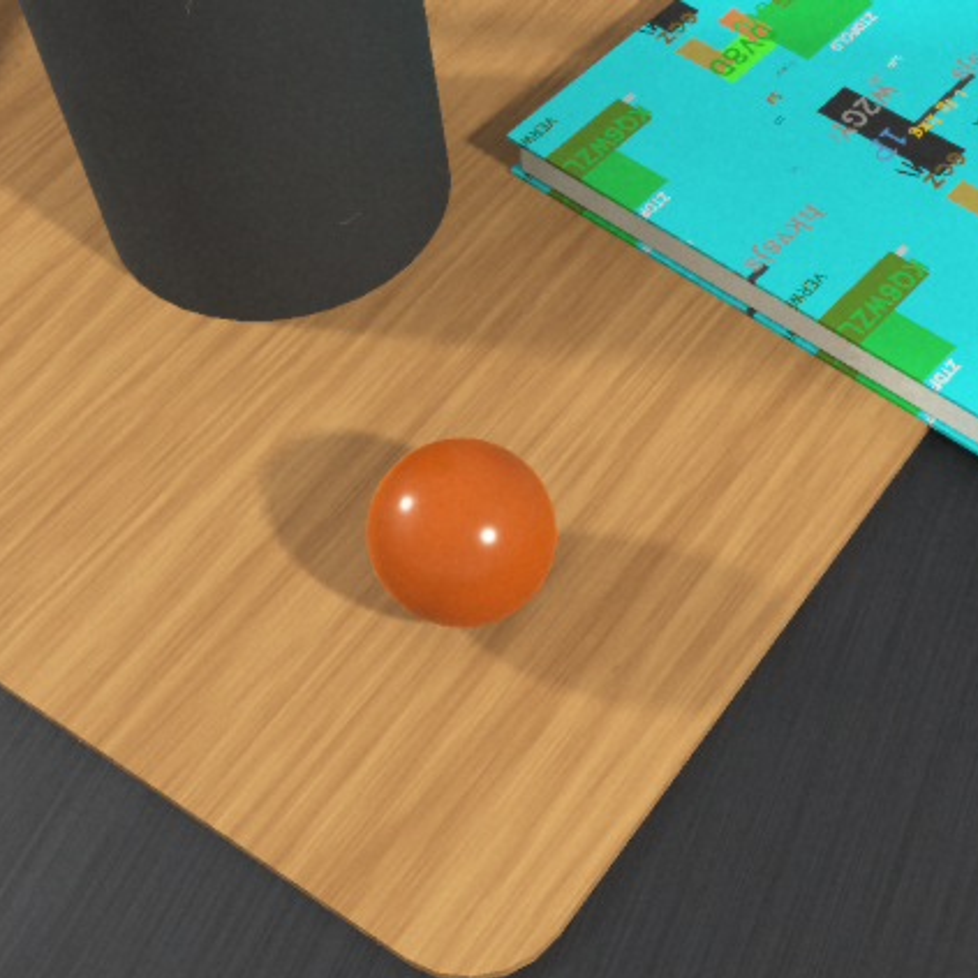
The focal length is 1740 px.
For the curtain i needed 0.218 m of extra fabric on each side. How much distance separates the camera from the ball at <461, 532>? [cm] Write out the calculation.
Physical size ≈ 3.0 cm
Endpoints: (394, 465), (528, 599)
Size in pixels = √((528 − 394)² + (599 − 465)²) = 190 px
Distance from the camera = focal length × physical size / size in pixels = 1740 × 3.0 / 190 = 27.5 cm
